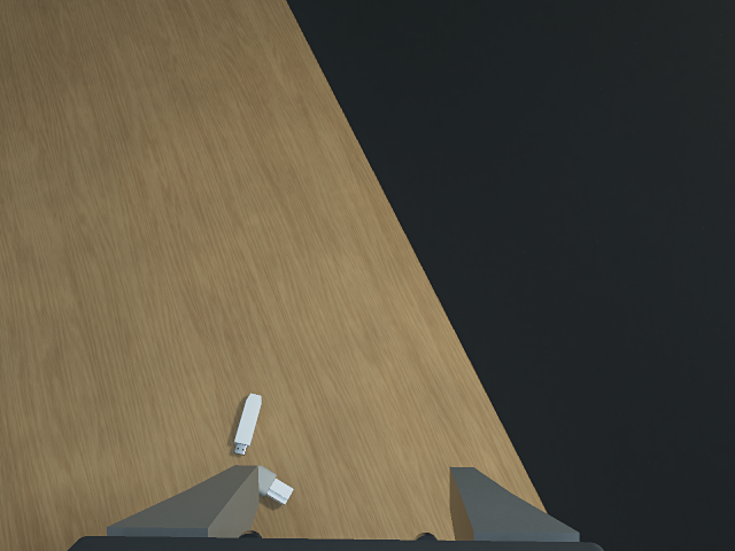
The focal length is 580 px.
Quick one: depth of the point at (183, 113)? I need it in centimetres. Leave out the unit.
55.8

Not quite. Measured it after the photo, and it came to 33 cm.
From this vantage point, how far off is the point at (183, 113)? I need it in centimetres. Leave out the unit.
33

